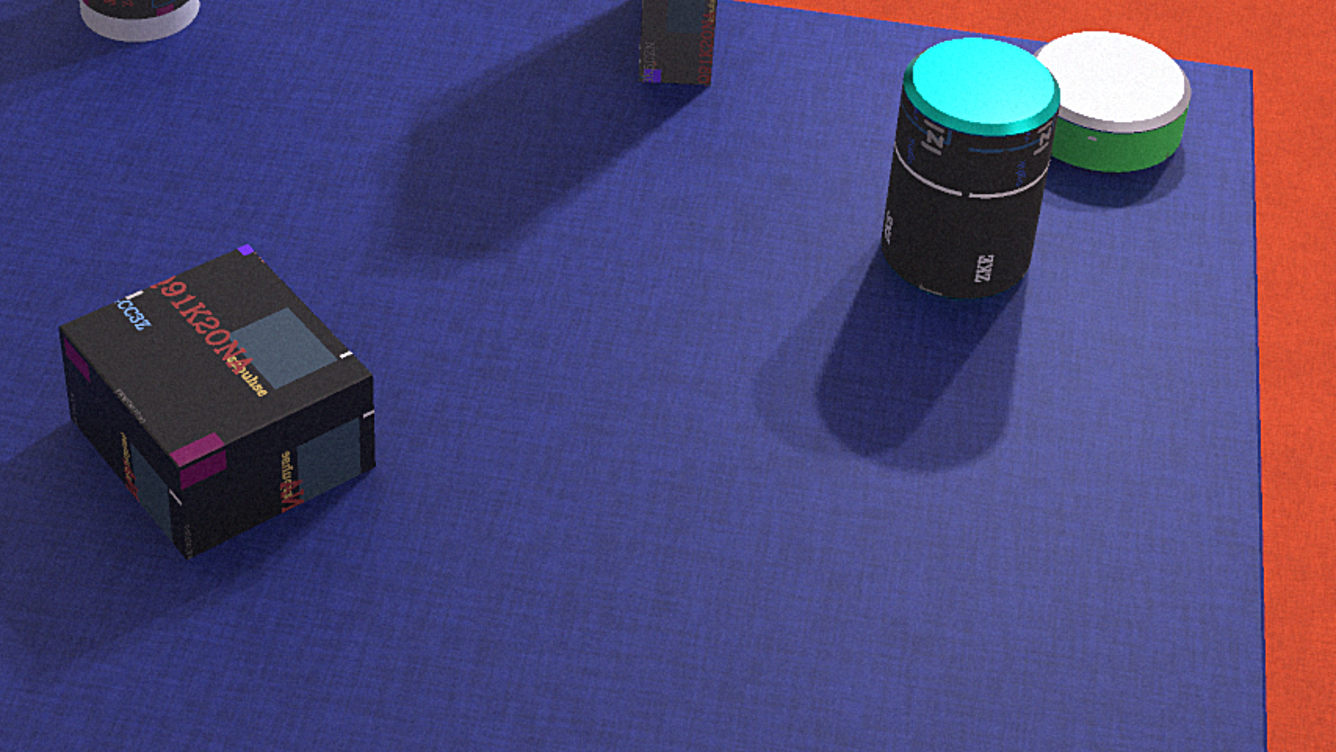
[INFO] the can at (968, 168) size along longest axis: 0.4ft
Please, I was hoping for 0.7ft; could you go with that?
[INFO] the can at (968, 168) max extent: 0.4ft
